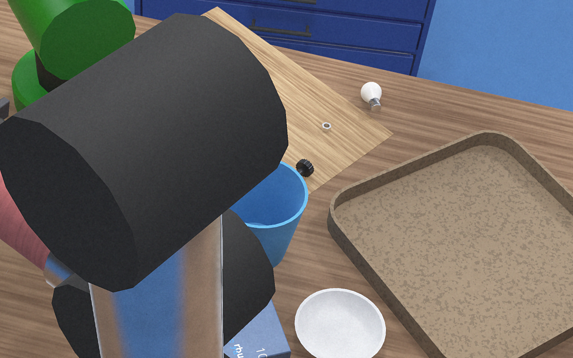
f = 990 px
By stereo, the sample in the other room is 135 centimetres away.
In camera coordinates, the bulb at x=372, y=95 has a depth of 111 centimetres.
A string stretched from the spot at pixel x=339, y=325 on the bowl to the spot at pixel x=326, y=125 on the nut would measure 26 centimetres.
